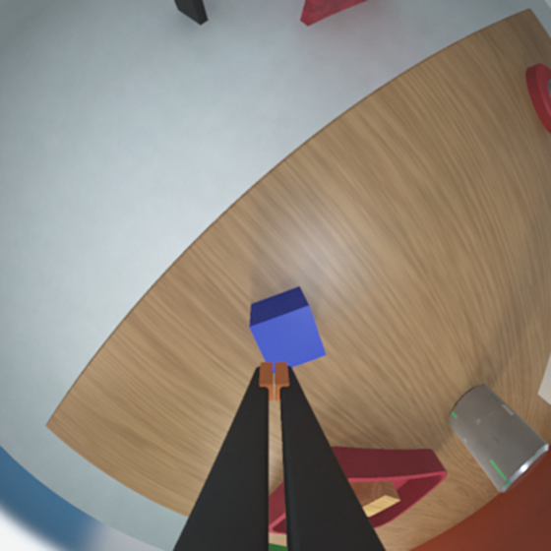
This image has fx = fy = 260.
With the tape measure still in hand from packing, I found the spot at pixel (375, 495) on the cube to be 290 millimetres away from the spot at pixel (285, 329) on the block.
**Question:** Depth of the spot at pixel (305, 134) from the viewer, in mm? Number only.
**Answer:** 1130

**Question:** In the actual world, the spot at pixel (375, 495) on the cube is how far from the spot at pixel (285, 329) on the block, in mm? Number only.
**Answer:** 290

